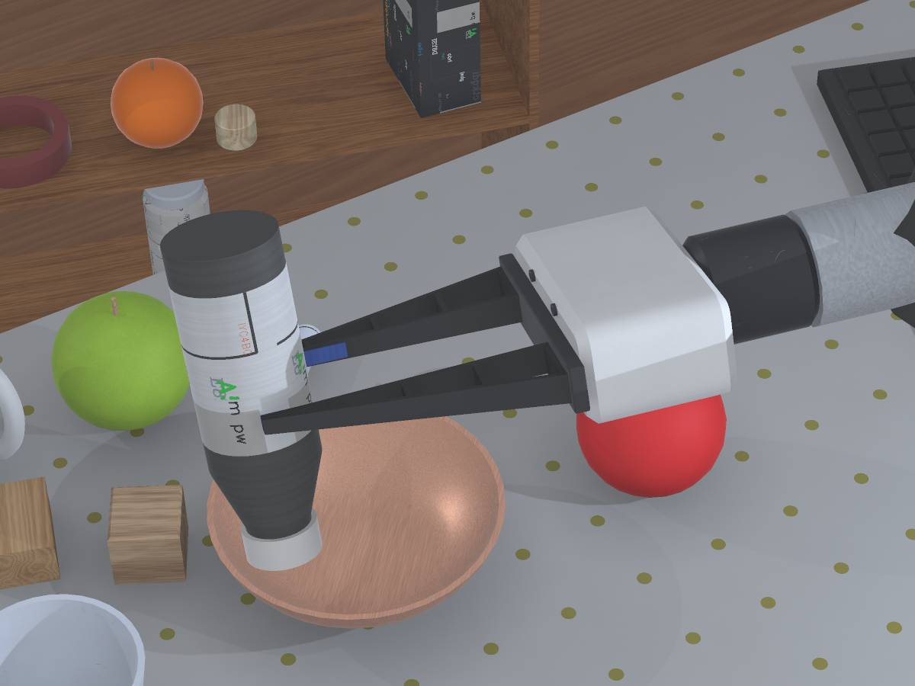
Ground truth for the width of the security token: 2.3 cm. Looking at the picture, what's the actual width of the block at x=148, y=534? roughly 3.9 cm
